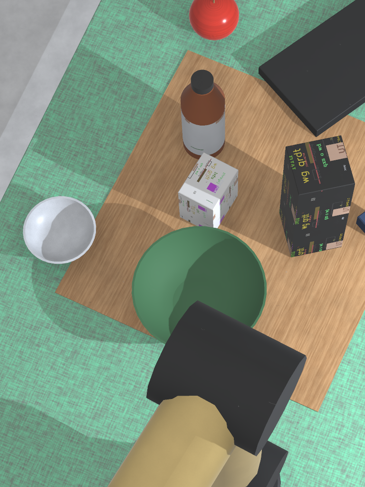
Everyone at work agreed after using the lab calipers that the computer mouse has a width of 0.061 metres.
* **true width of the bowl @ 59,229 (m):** 0.1
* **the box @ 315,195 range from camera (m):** 1.69
